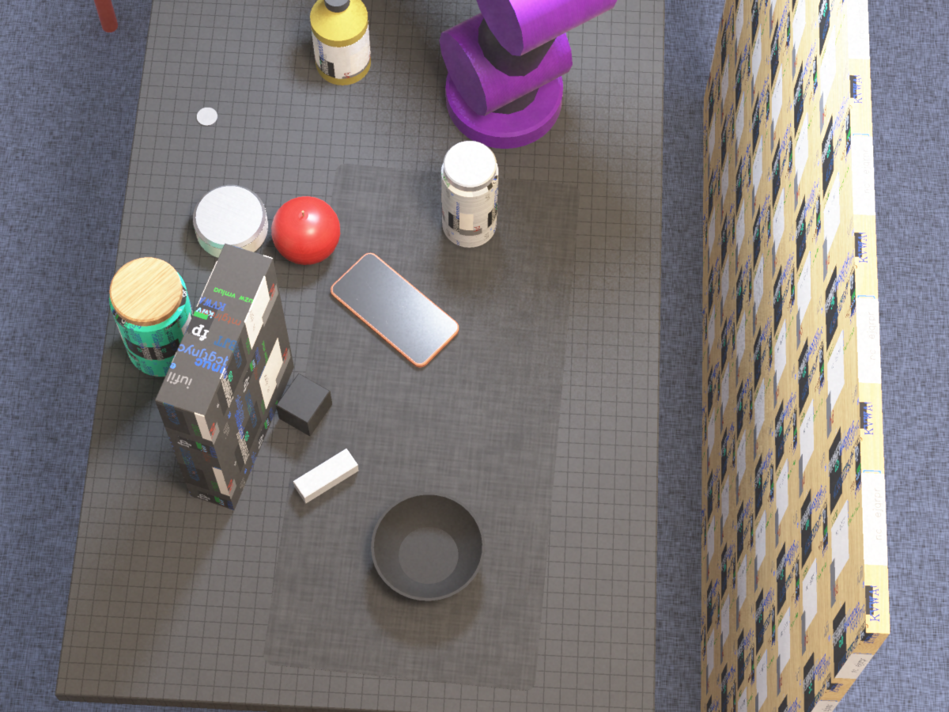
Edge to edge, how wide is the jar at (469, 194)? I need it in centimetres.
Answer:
6 cm
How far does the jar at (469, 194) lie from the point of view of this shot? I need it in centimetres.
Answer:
217 cm
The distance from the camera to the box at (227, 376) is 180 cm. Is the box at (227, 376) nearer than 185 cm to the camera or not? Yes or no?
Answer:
yes
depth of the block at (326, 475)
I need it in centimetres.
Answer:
199 cm
